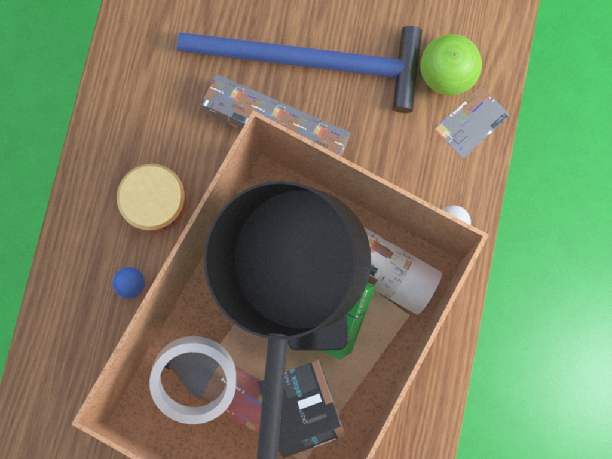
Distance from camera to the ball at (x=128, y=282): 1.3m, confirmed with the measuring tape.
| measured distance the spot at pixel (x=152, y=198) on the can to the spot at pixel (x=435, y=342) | 0.4m |
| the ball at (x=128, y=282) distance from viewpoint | 1.3m |
